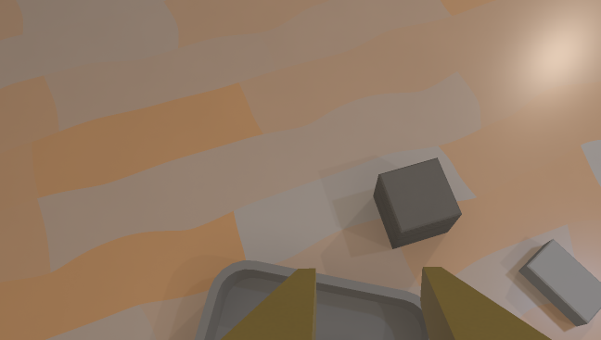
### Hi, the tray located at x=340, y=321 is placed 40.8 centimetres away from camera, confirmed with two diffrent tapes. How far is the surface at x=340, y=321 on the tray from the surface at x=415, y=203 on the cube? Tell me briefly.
Straight line: 11.7 centimetres.

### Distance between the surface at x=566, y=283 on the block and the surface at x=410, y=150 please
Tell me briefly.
Straight line: 18 centimetres.

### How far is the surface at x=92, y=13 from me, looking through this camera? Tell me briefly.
It's 55.7 centimetres away.

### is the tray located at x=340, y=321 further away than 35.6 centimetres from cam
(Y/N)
Y.

